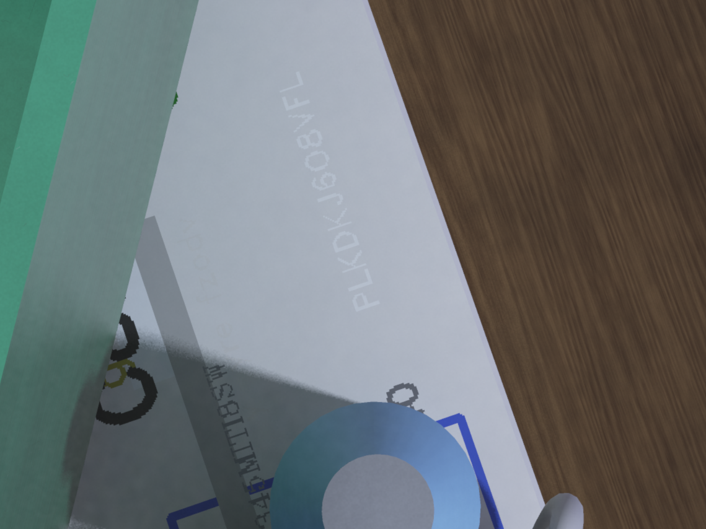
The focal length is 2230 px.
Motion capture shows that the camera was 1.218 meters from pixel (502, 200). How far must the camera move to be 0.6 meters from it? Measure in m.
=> 0.618 meters
